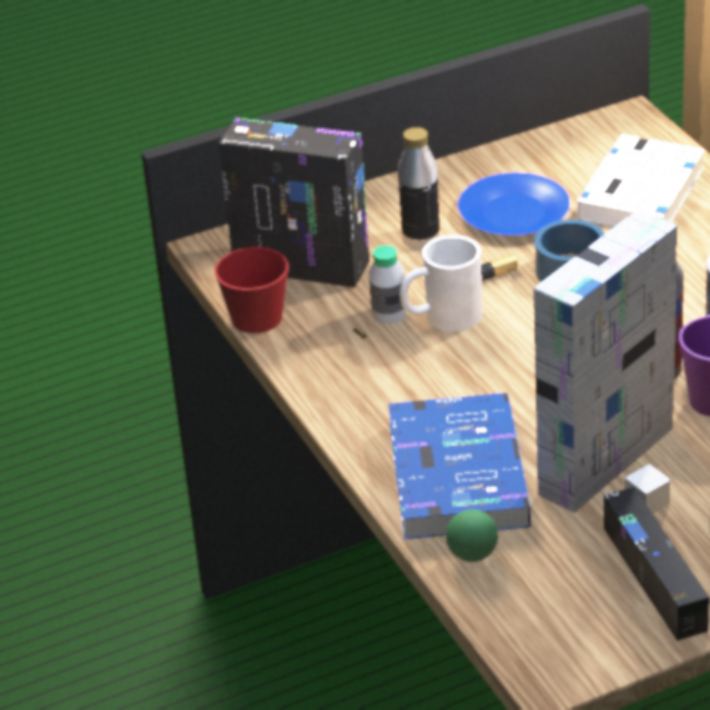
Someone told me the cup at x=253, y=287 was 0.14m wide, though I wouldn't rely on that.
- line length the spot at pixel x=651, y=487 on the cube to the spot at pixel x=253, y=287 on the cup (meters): 0.63
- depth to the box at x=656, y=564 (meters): 2.55
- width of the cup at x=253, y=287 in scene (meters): 0.08
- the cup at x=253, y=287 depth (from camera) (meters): 3.02
